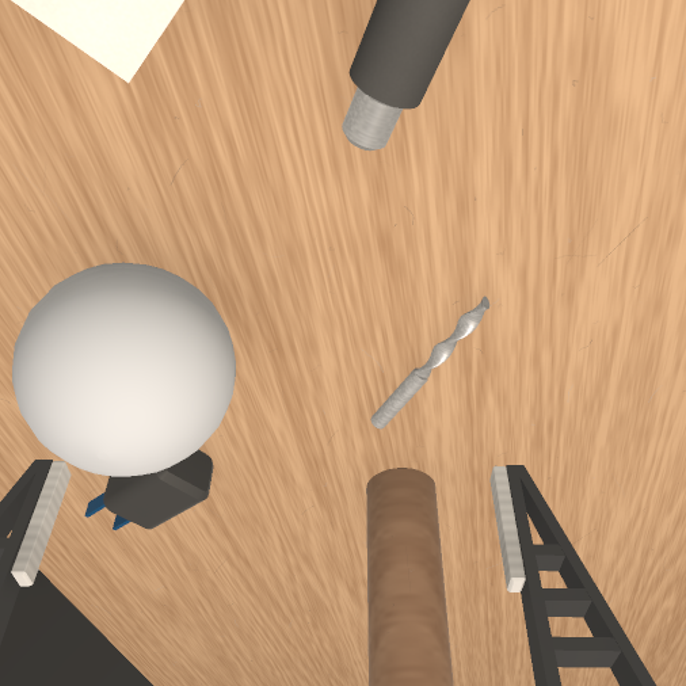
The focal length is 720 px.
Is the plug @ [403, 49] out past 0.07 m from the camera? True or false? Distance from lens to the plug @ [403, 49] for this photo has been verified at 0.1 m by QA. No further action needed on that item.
True
